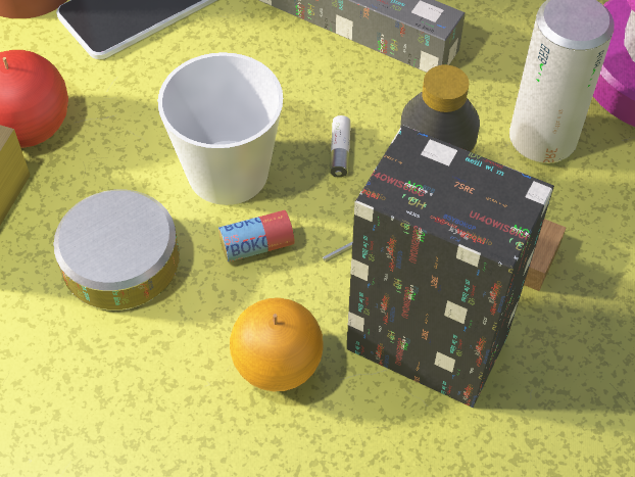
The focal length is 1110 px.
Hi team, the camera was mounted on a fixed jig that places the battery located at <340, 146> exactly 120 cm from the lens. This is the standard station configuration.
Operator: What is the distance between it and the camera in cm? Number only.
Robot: 120
